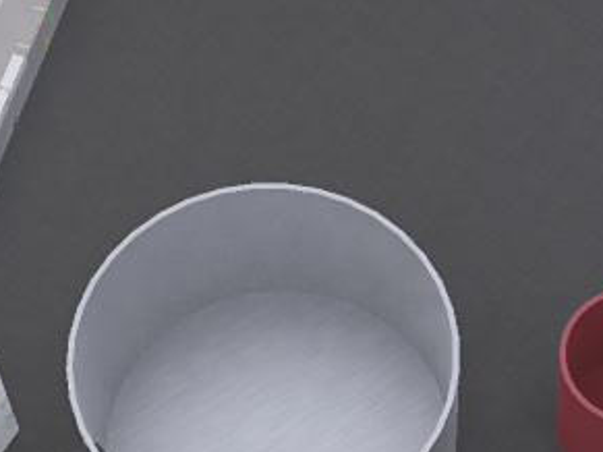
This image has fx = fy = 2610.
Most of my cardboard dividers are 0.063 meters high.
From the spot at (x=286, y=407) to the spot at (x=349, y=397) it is 0.03 meters.
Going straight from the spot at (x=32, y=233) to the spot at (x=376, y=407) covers 0.23 meters.
